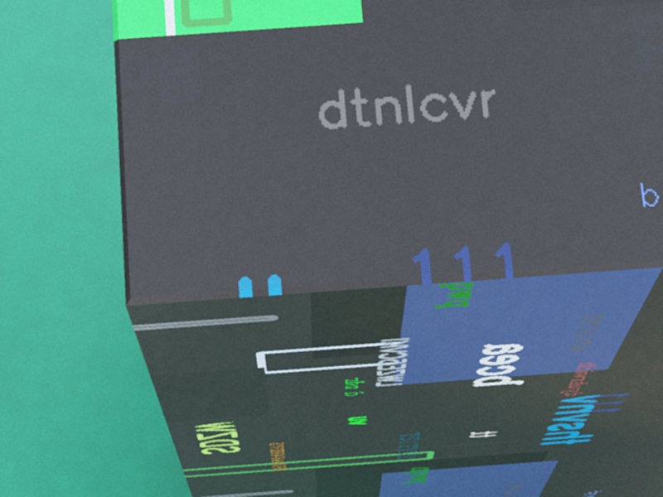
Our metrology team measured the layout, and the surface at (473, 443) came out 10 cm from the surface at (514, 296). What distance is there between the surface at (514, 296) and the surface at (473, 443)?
10 cm
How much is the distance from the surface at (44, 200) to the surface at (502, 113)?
~32.5 cm
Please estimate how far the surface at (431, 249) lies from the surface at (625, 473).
~16 cm
